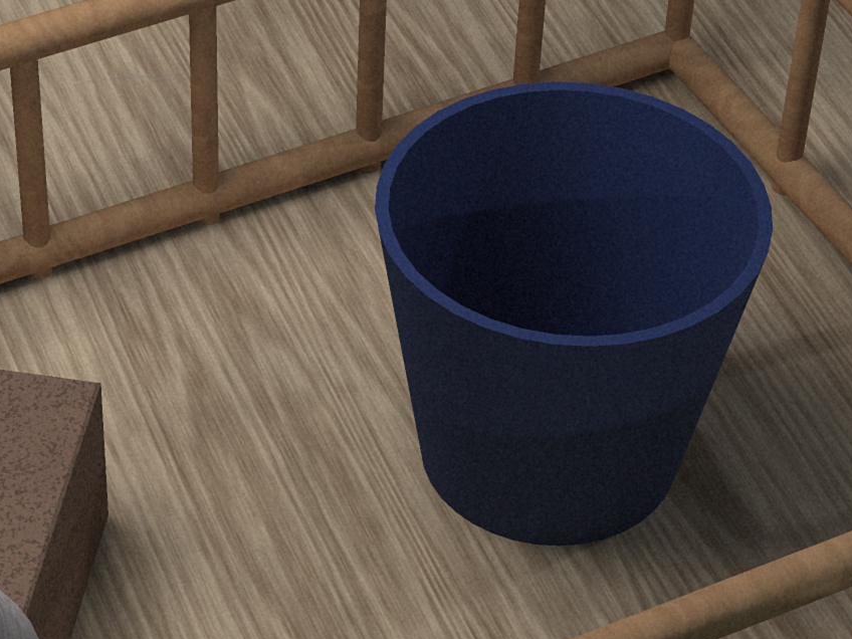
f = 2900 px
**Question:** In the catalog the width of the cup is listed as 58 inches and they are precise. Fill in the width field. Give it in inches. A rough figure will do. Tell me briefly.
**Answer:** That 58 inches doesn't fit this picture. I'd estimate 3 inches.

